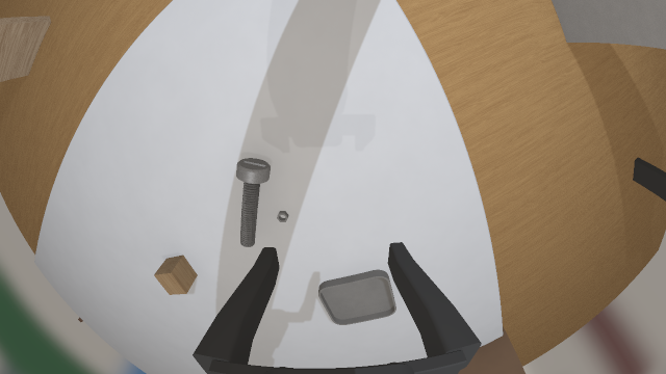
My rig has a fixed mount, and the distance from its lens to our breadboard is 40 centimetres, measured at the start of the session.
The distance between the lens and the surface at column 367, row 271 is 35 centimetres.
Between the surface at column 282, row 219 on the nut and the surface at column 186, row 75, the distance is 22 centimetres.
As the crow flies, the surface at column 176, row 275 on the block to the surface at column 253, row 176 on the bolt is 23 centimetres.
